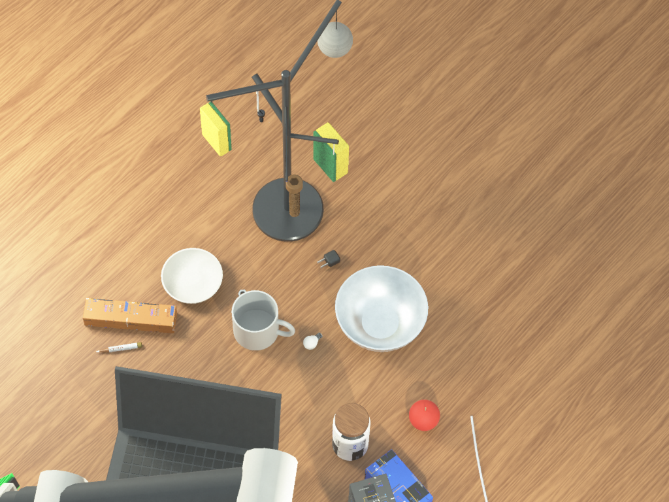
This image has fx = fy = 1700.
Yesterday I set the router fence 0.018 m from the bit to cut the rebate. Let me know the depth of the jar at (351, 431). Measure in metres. 3.1 m
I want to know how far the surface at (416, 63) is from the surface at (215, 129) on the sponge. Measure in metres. 0.8 m
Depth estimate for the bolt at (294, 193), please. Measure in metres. 3.1 m
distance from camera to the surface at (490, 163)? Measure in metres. 3.6 m
